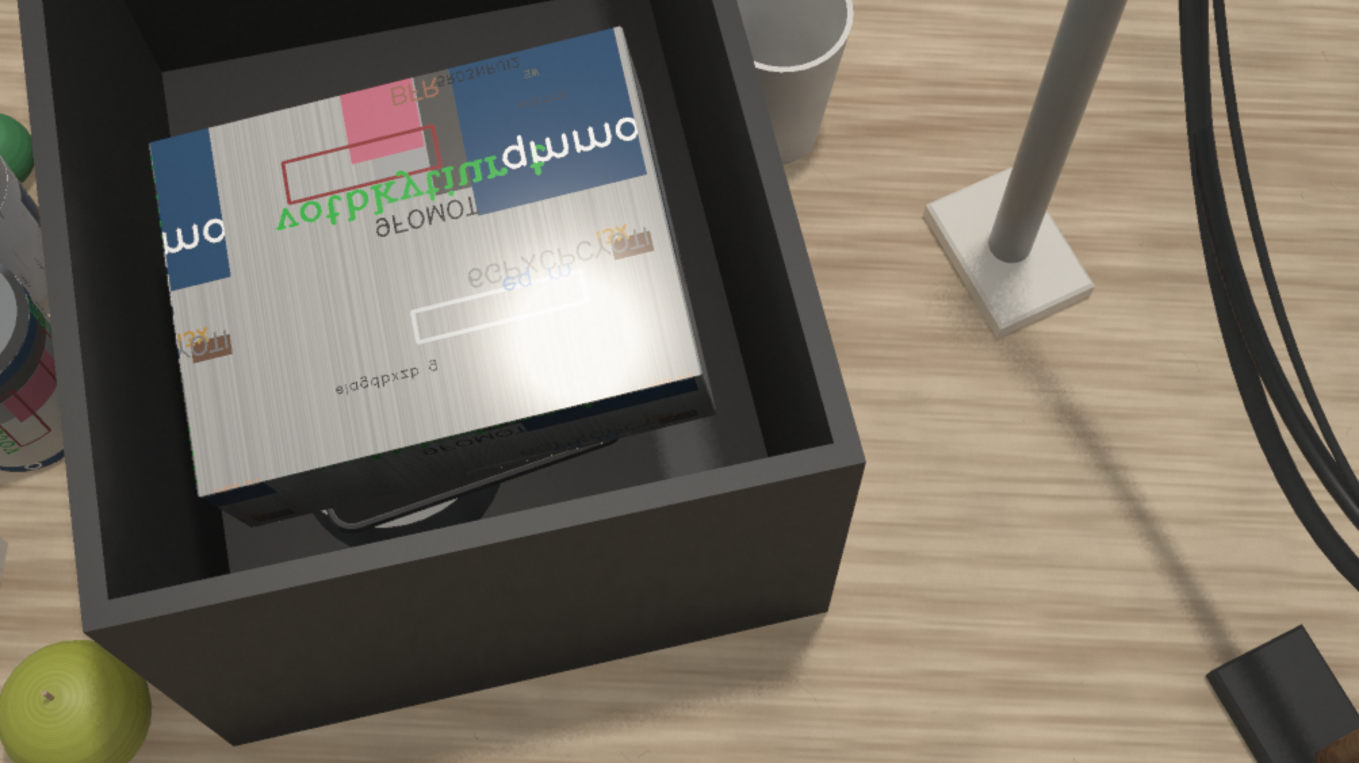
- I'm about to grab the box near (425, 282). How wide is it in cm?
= 21.6
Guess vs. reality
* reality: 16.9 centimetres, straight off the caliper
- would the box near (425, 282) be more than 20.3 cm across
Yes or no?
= No.
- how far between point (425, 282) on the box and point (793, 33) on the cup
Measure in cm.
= 23.8
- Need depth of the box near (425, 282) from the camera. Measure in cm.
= 57.2
